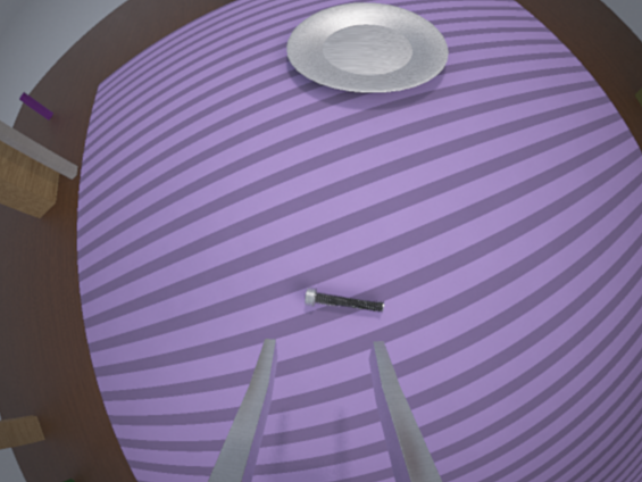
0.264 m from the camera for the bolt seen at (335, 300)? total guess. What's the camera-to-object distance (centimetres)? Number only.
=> 20.6
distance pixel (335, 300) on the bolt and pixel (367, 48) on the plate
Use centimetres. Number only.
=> 29
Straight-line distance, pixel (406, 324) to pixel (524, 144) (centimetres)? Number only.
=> 22.5
